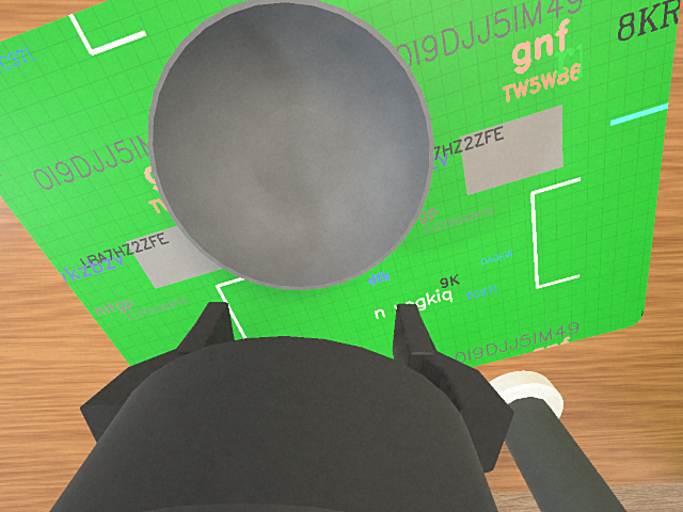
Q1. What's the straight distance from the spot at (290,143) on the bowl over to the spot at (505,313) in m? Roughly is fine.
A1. 0.25 m.

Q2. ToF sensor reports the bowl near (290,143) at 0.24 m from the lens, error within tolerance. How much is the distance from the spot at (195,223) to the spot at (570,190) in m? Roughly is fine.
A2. 0.29 m.

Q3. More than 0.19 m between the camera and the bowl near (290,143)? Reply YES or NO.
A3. YES.

